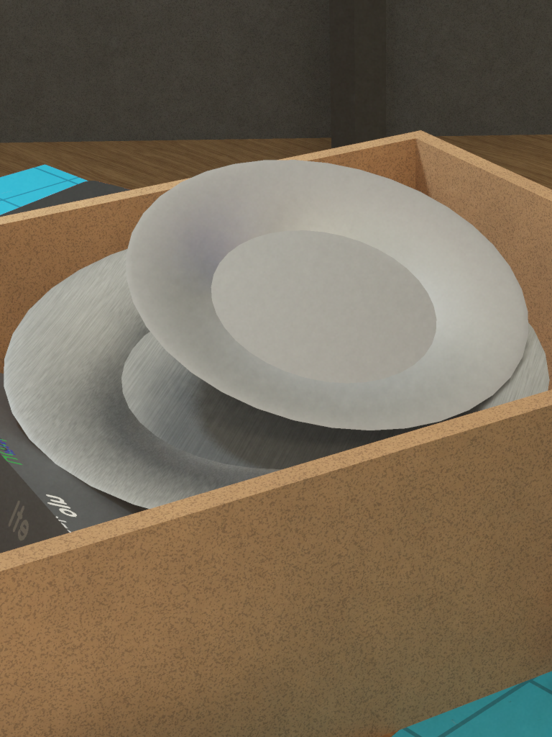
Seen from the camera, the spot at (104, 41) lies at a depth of 130 inches.
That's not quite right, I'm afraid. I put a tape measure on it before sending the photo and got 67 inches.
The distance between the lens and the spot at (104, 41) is 67 inches.
